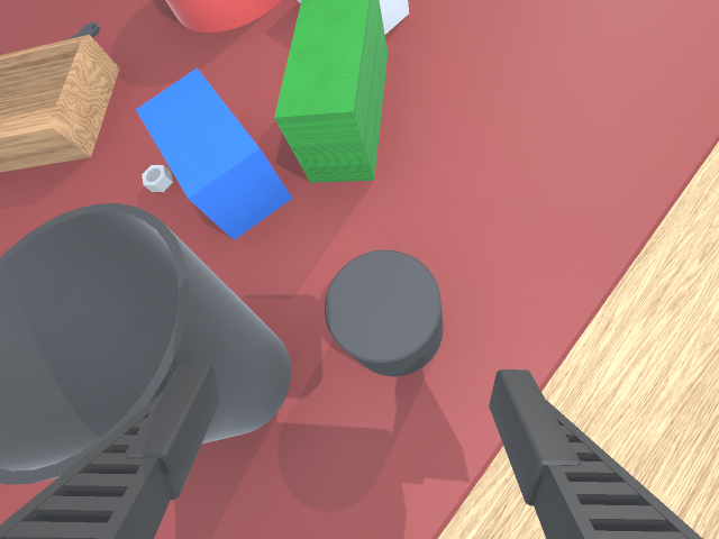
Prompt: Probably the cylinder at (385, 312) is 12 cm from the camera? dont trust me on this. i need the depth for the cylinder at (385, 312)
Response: 16 cm

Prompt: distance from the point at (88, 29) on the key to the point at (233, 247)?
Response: 29.5 cm

